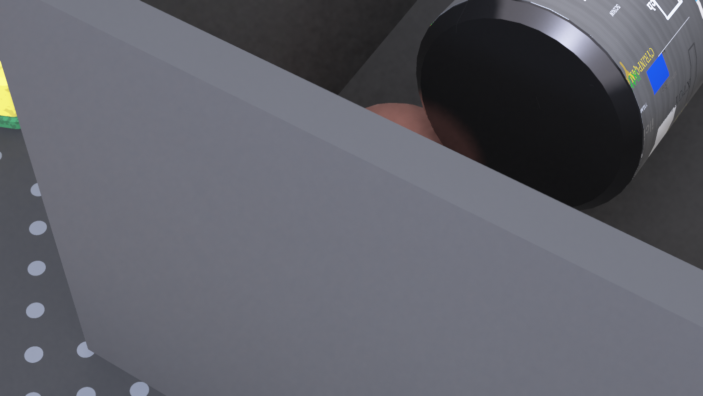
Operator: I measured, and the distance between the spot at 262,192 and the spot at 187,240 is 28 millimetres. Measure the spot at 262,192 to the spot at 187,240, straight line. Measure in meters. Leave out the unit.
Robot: 0.028
